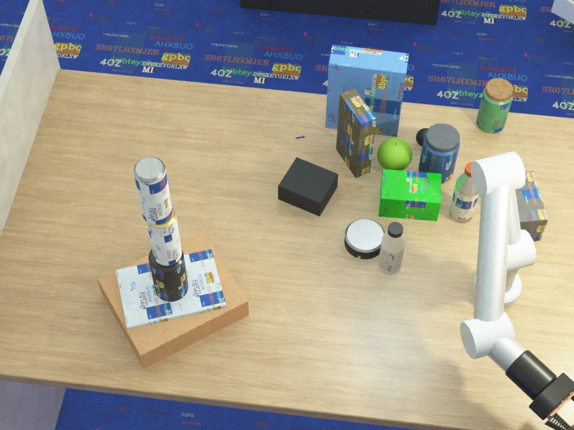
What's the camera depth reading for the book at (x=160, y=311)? approximately 6.4 ft
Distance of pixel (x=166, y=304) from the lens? approximately 6.4 ft
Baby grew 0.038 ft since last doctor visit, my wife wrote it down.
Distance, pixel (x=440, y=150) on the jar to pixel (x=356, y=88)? approximately 0.8 ft
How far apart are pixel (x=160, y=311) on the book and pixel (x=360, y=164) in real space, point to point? approximately 1.8 ft
